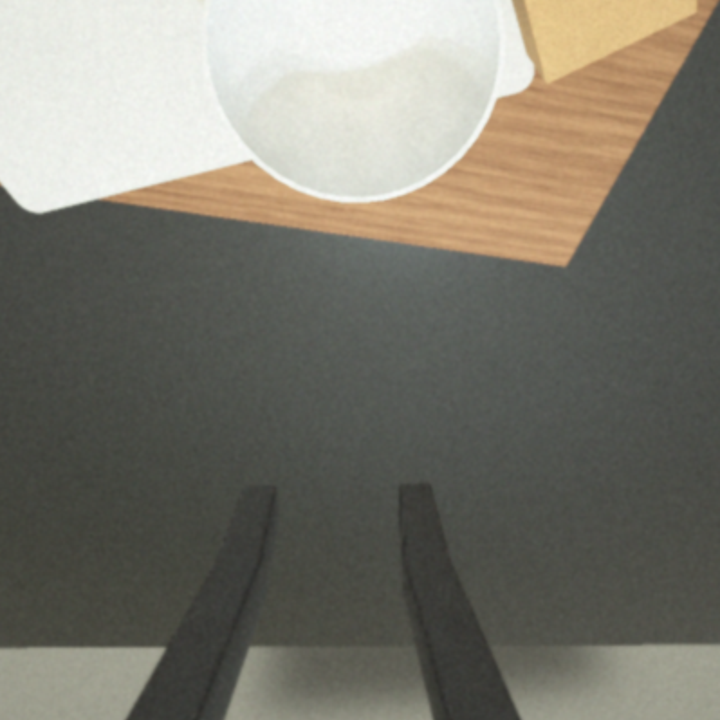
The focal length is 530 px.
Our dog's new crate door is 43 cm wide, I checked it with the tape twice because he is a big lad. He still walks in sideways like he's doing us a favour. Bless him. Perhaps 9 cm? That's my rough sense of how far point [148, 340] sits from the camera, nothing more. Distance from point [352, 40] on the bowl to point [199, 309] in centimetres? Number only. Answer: 131
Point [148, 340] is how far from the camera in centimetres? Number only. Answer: 167
